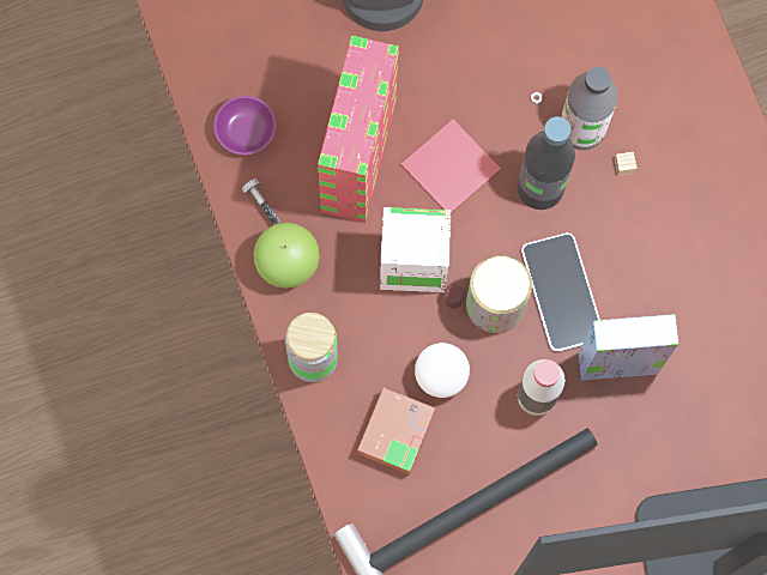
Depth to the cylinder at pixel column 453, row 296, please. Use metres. 2.53 m
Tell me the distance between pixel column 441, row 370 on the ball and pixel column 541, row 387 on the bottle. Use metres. 0.13 m
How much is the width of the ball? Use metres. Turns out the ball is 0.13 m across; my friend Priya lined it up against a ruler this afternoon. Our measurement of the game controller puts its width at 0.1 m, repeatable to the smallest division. 0.13 m
